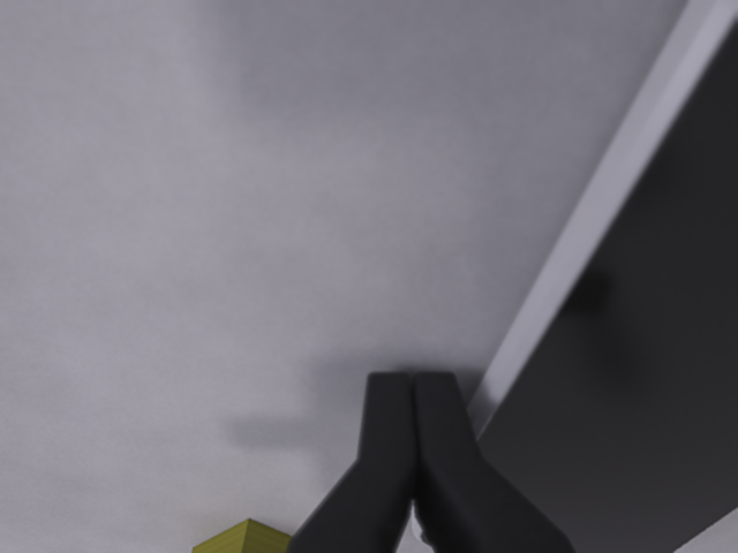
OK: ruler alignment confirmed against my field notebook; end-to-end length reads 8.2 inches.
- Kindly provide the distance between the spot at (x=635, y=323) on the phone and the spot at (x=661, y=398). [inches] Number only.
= 0.9
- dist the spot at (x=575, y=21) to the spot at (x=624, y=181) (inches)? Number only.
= 0.8
